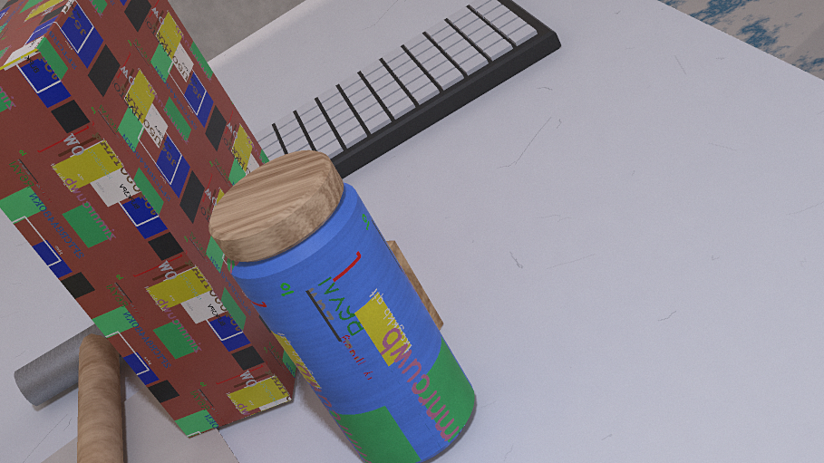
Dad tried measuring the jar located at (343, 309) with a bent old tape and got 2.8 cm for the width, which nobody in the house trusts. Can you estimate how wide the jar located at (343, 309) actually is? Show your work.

Depth ≈ 48.6 cm
Endpoints: (286, 351), (404, 272)
Size in pixels = √((404 - 286)² + (351 - 272)²) = 142 px
Focal length ≈ 1150 px
Physical size = depth × size in pixels / focal length = 48.6 × 142 / 1150 = 6.0 cm
